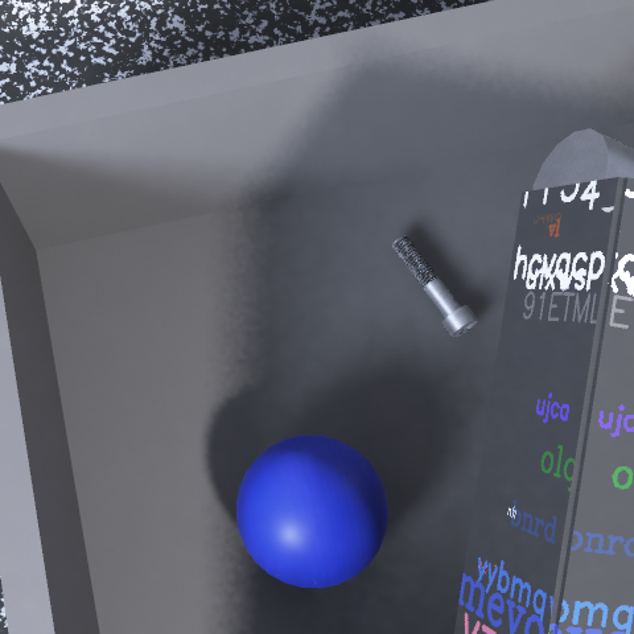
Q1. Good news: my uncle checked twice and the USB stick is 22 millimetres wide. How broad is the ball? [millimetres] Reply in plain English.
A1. roughly 40 millimetres

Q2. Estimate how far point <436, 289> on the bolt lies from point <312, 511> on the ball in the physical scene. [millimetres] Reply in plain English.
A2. 90 millimetres

